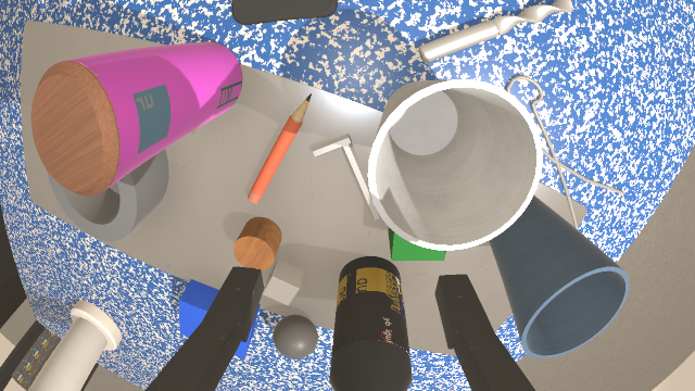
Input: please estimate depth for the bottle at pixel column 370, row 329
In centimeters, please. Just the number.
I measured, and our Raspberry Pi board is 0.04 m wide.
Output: 19.2
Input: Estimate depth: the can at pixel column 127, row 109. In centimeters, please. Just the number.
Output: 8.9
